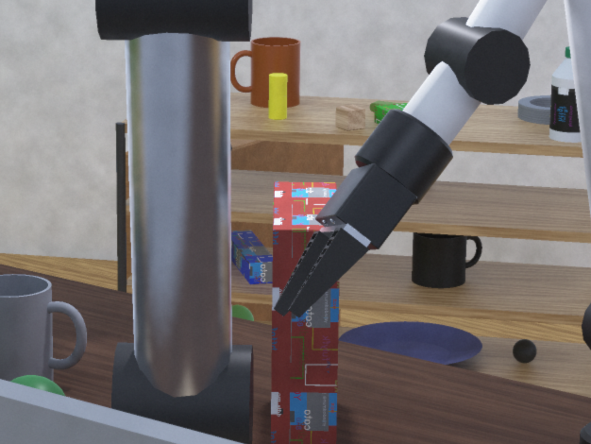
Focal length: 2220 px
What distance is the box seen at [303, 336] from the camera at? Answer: approximately 1.86m
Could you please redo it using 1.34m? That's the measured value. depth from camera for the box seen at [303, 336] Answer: 1.34m
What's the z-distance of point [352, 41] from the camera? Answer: approximately 3.56m
